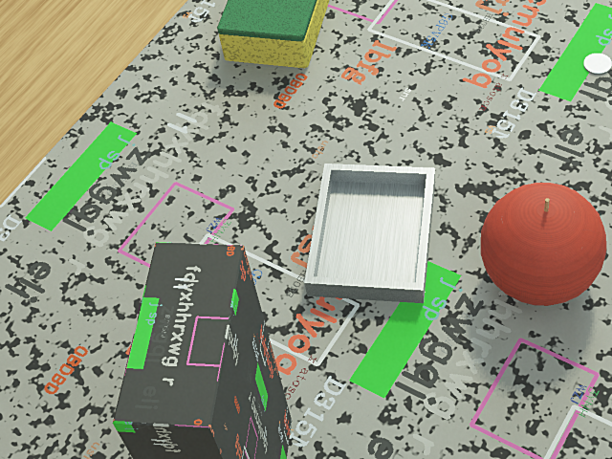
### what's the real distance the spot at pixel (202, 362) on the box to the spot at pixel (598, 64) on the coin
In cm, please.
~45.3 cm

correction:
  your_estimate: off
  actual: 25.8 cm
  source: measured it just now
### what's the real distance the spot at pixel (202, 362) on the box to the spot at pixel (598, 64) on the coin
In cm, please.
25.8 cm

